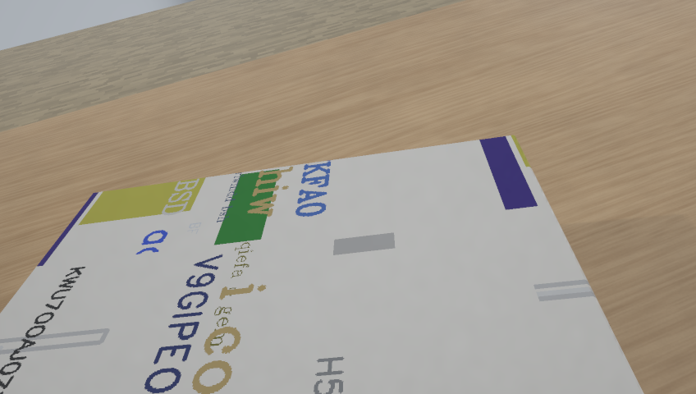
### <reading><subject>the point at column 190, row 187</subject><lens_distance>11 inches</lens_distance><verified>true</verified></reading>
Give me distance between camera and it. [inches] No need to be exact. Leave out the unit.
11

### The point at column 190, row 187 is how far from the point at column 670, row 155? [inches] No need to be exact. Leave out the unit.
12

